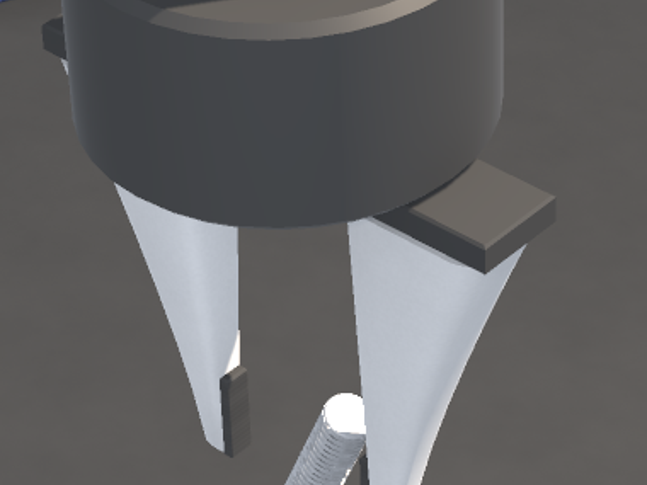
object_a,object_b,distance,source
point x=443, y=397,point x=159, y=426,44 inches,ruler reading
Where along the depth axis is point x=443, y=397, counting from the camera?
18.9 inches.
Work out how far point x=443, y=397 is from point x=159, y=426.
44 inches.
